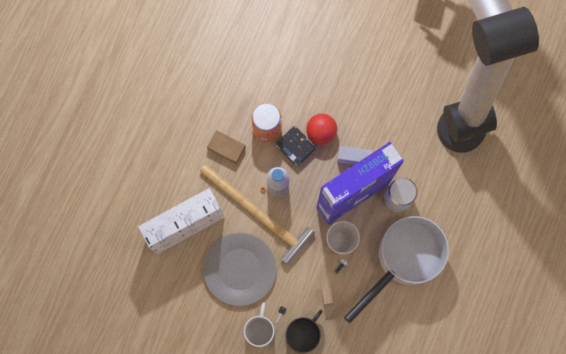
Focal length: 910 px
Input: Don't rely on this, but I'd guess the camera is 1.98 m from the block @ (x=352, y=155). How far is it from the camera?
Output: 2.41 m
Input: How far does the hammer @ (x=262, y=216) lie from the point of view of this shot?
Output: 2.4 m
